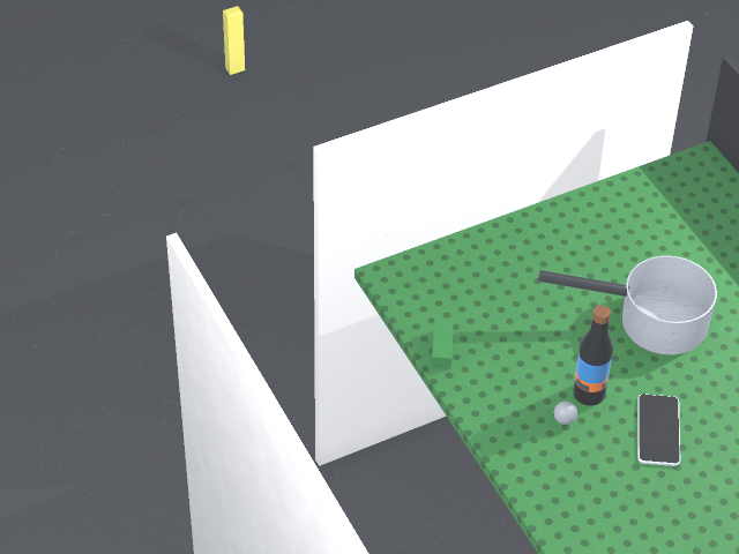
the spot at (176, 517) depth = 4.44 m
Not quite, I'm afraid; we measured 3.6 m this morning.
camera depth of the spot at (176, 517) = 3.6 m
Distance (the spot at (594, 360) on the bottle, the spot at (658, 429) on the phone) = 0.15 m
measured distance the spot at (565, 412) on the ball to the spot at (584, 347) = 0.1 m
